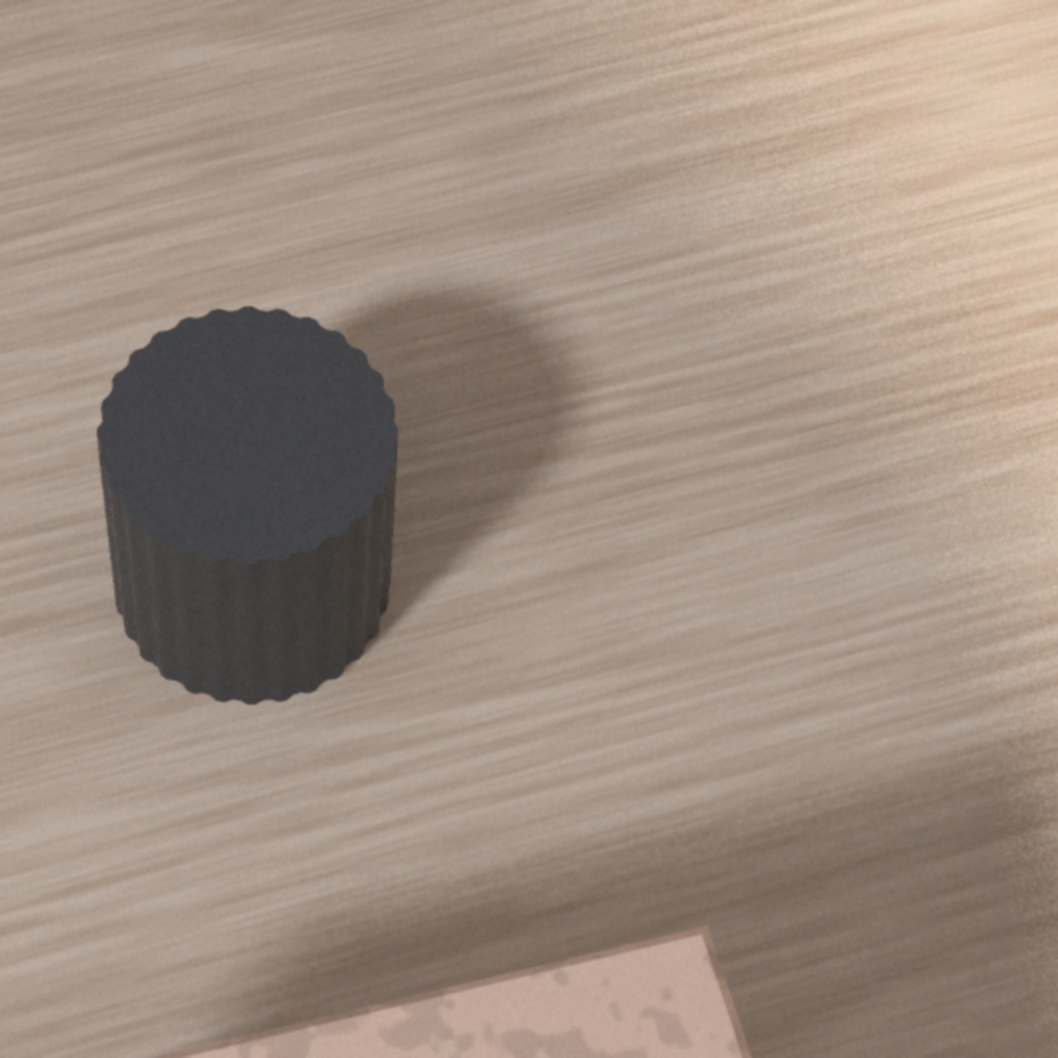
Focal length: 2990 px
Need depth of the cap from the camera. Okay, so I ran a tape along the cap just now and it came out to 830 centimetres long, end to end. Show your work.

830 centimetres can't be right, so I'll go by the picture.
Real size ≈ 3.7 cm
Opposite edges: (235, 310), (274, 700)
Apparent size = √((274 − 235)² + (700 − 310)²) = 392 px
Distance from the camera = focal length × real size / apparent size = 2990 × 3.7 / 392 = 28.2 cm
